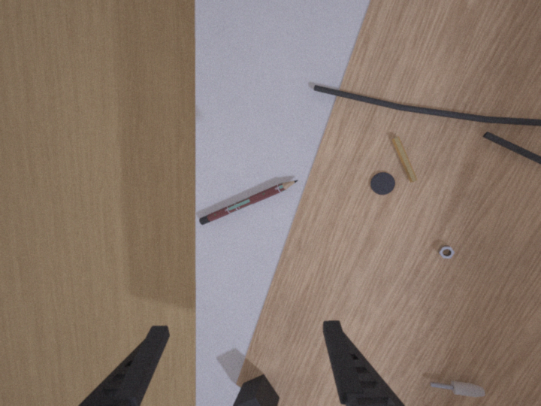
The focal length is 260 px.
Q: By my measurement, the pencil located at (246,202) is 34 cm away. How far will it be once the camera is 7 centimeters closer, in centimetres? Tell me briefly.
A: It works out to 27 centimeters.
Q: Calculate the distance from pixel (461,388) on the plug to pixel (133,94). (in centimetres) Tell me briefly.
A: 168.2 centimeters
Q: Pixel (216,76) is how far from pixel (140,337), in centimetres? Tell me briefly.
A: 188.1 centimeters
